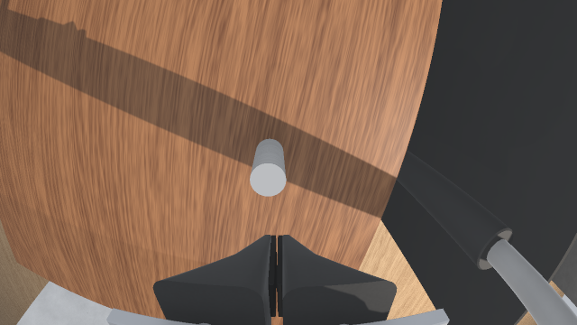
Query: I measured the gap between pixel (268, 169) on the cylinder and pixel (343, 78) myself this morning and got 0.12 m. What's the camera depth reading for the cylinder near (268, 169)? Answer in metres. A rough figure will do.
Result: 0.2 m
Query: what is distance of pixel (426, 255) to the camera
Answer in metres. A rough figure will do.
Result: 0.63 m
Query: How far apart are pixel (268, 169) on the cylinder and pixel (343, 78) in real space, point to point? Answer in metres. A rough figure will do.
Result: 0.12 m
